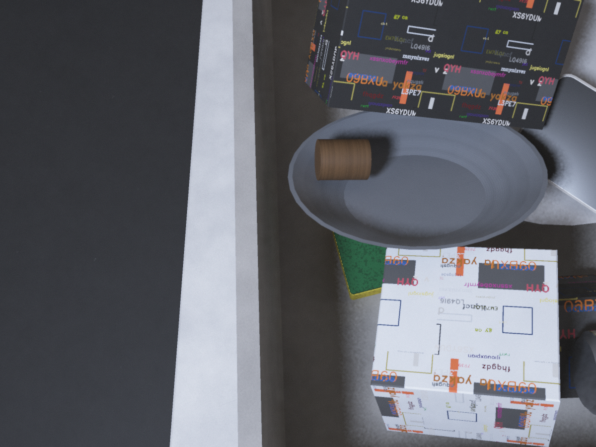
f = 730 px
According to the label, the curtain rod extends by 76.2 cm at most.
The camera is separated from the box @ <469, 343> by 39.5 cm.
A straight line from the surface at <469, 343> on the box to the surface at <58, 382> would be 113.6 cm long.
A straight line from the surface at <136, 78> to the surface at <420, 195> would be 118.1 cm long.
